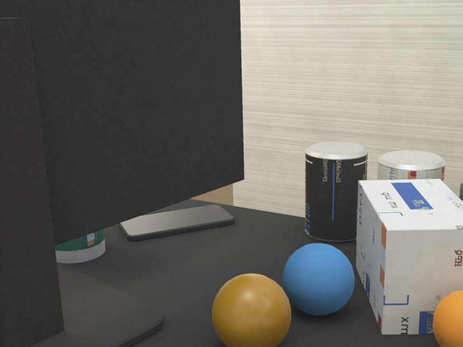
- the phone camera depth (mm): 817
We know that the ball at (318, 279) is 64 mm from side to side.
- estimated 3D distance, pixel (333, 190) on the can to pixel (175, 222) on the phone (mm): 212
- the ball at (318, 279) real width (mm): 64
